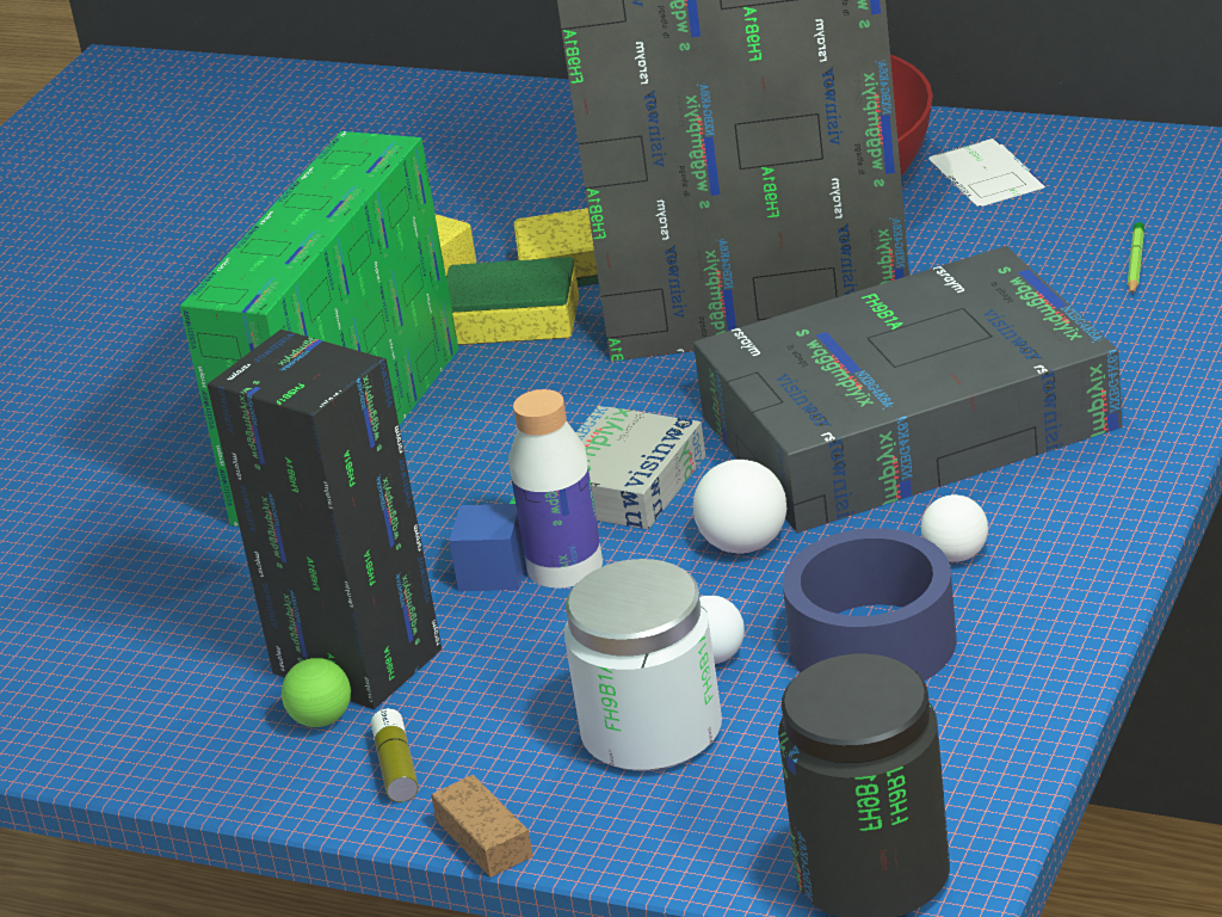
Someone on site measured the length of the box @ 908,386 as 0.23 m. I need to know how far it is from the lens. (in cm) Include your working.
Physical size ≈ 23.0 cm, as given
Edge pixels: (725, 443), (1094, 329)
Size in pixels = √((1094 − 725)² + (443 − 329)²) = 386 px
Focal length ≈ 3240 px
Distance from the camera = focal length × physical size ÷ size in pixels = 3240 × 23.0 ÷ 386 = 193.1 cm
